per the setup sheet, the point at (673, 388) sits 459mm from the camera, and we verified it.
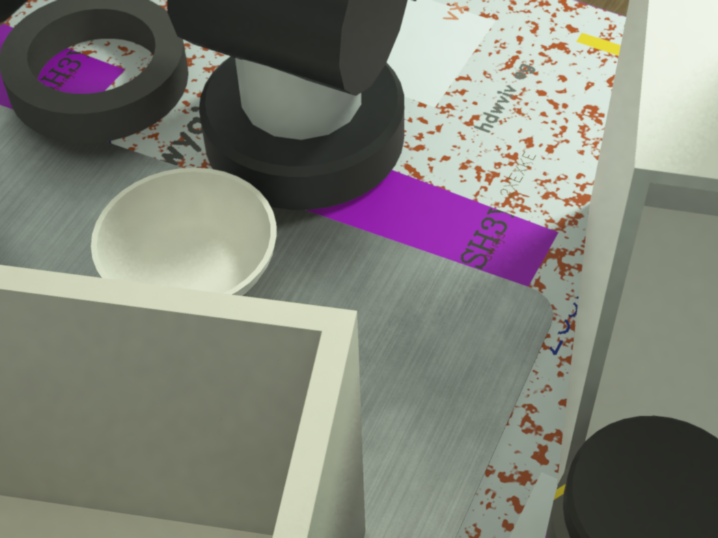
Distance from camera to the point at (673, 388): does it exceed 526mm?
No
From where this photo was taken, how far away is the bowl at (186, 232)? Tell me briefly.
514mm from the camera.
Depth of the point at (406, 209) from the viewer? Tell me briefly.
That's 525mm.
